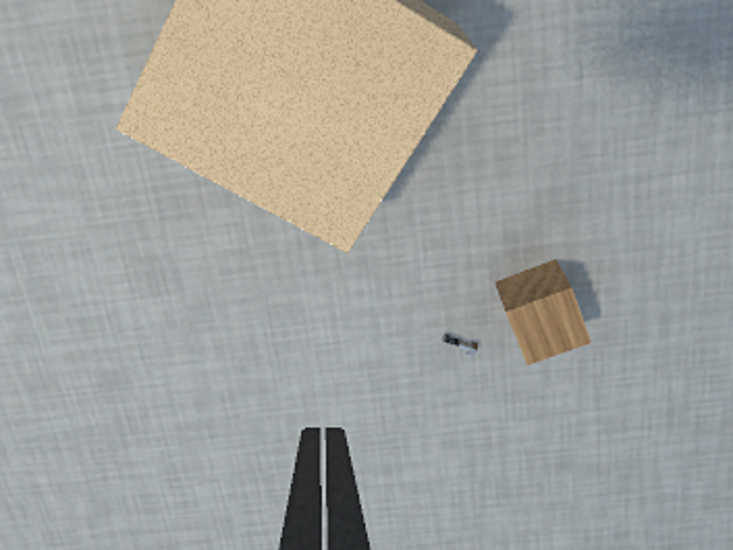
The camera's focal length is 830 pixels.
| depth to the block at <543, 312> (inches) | 20.7 |
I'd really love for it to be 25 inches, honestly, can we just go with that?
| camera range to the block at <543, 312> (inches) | 20.7 |
